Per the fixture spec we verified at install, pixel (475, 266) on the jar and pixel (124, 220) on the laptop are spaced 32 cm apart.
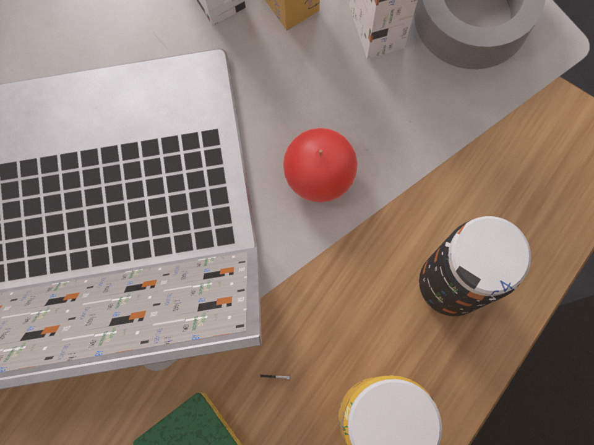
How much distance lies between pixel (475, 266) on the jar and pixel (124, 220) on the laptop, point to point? 32 cm.
